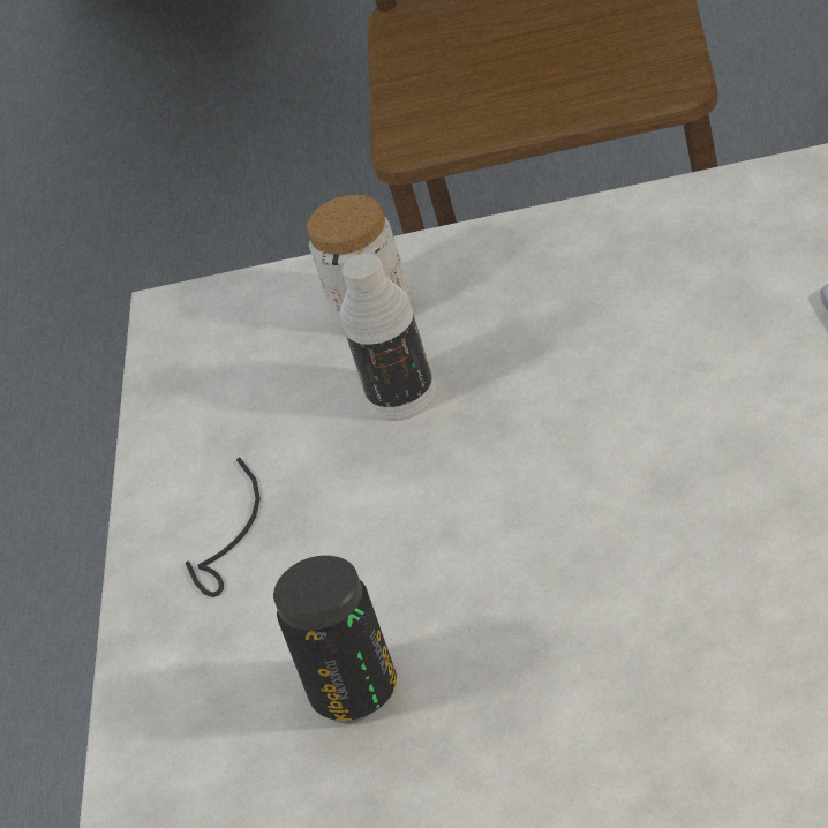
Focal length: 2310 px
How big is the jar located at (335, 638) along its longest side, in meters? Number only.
0.12

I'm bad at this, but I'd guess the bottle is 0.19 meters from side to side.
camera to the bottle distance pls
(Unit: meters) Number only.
1.76

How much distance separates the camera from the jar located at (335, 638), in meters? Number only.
1.53

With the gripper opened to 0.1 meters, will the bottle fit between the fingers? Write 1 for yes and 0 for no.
1

